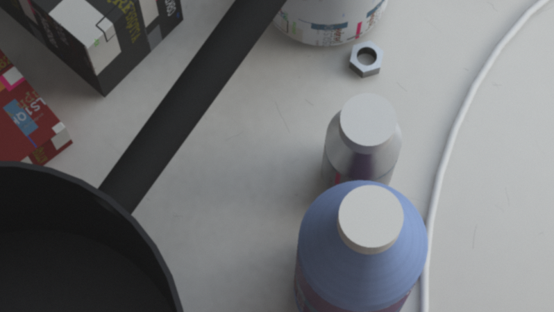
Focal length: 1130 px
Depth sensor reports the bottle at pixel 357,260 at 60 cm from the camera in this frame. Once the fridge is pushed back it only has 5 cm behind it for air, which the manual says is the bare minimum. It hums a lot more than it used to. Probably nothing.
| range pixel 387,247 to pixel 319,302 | 8 cm. |
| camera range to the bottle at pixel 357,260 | 60 cm. |
